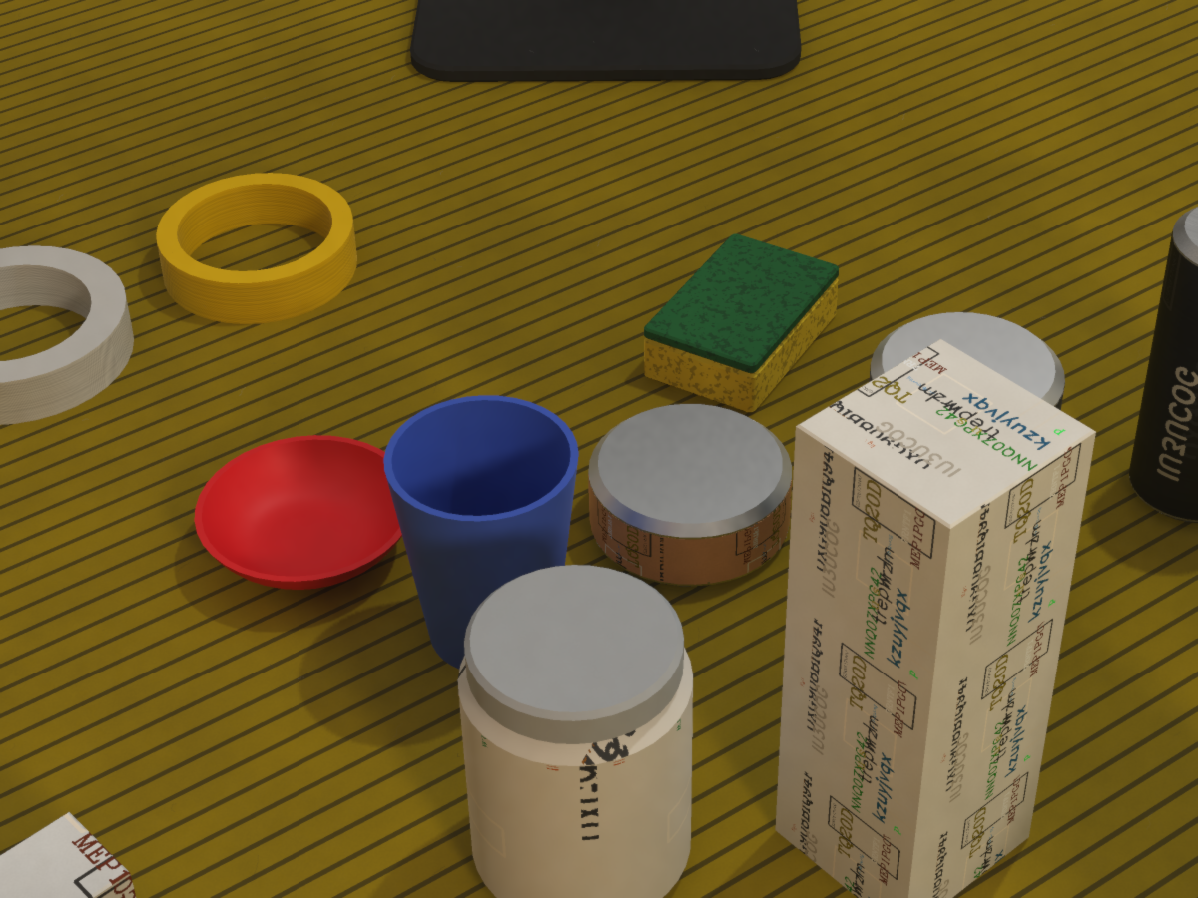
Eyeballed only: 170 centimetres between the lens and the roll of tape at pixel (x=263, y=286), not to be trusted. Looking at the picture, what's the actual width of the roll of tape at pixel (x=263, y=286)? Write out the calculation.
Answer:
Distance ≈ 105.5 cm
Opposite edges: (160, 260), (355, 236)
Apparent span = √((355 − 160)² + (260 − 236)²) = 196 px
Focal length ≈ 2190 px
True span = distance × apparent span ÷ focal length = 105.5 × 196 ÷ 2190 = 9.4 cm
